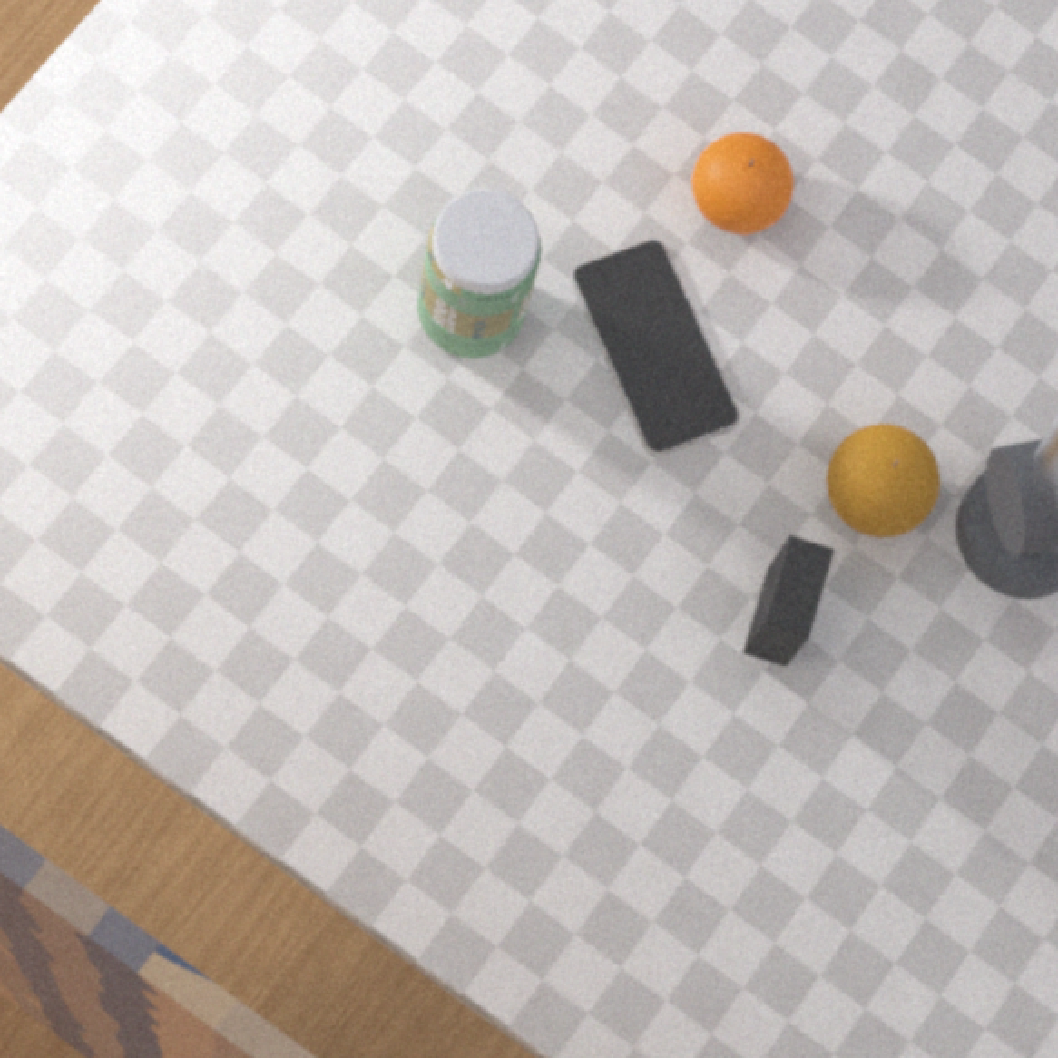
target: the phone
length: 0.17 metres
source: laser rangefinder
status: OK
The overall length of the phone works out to 0.17 metres.
